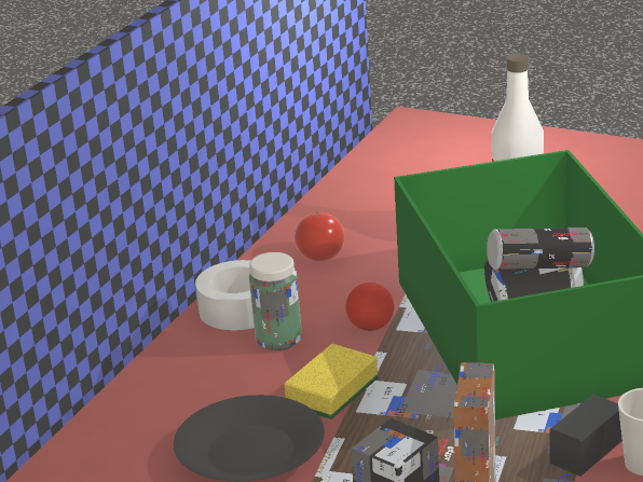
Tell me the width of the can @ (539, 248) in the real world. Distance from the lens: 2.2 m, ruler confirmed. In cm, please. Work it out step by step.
Depth ≈ 220.0 cm (your figure)
Edges: (540, 229), (540, 268)
Apparent size = 268 - 229 = 39 px
Focal length ≈ 1600 px
Physical size = depth * apparent size / focal length = 220.0 * 39 / 1600 = 5.4 cm
